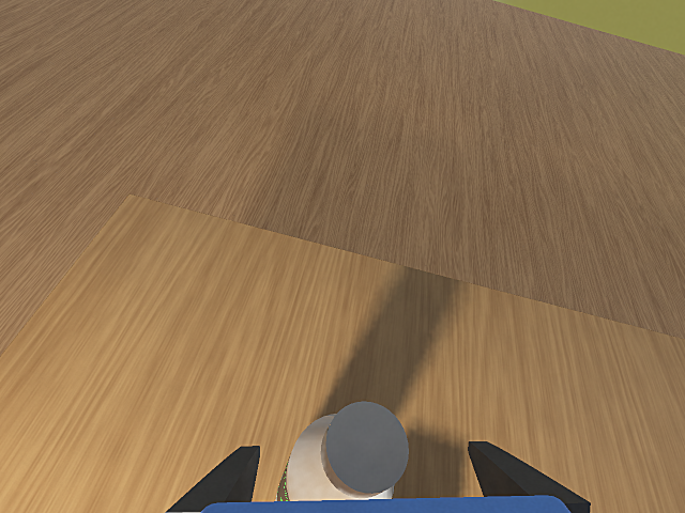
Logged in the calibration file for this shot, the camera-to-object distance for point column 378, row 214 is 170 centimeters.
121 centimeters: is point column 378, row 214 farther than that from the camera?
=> yes
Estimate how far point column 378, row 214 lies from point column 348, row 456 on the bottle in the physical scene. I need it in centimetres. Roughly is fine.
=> ~159 centimeters
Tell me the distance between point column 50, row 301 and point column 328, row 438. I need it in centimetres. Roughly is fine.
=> ~28 centimeters
